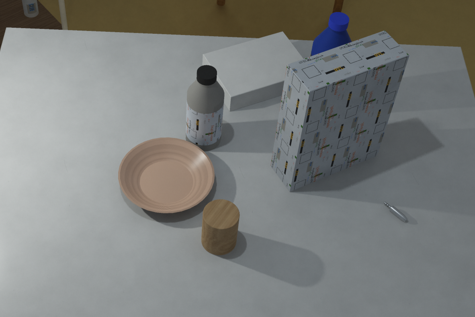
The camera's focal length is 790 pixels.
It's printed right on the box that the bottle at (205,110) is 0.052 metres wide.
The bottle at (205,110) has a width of 0.052 metres.
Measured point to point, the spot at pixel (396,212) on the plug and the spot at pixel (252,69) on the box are 0.322 metres apart.
